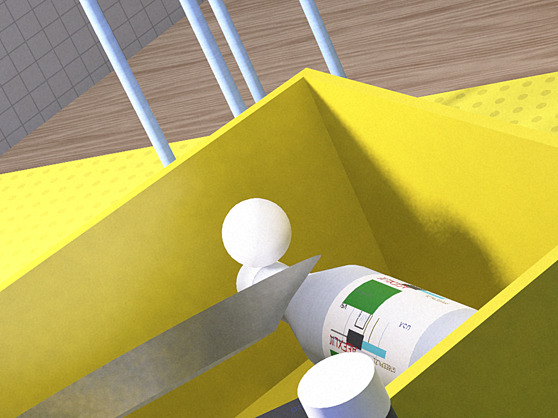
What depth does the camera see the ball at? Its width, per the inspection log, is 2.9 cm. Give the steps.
Real span ≈ 2.9 cm, as given
Endpoints: (226, 217), (287, 248)
Span in pixels = √((287 − 226)² + (248 − 217)²) = 68 px
Focal length ≈ 1540 px
Distance from the camera = focal length × real span ÷ span in pixels = 1540 × 2.9 ÷ 68 = 65.7 cm
